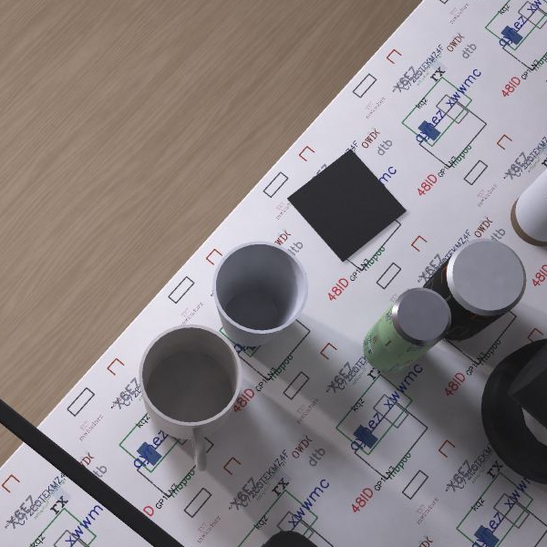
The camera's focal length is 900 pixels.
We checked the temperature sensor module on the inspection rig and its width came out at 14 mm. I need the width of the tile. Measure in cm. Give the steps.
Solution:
Distance from the camera ≈ 94.8 cm
Endpoints: (316, 231), (376, 178)
Apparent size = √((376 − 316)² + (231 − 178)²) = 80 px
Physical size = distance from the camera × apparent size ÷ focal length = 94.8 × 80 ÷ 900 = 8.4 cm
